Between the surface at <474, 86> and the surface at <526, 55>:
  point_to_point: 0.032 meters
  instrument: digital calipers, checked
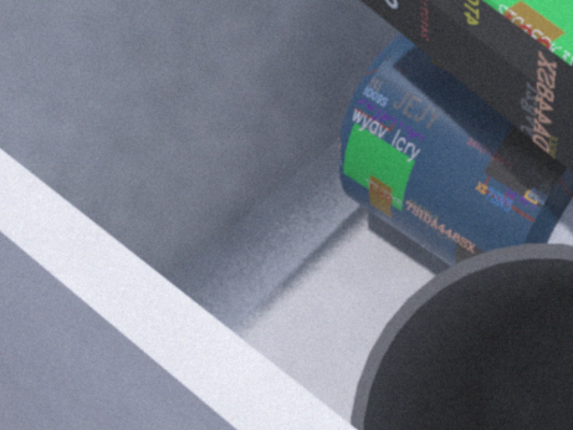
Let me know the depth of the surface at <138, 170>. 0.353 meters
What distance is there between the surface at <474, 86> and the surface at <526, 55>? 0.032 meters
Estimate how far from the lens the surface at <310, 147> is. 0.426 meters
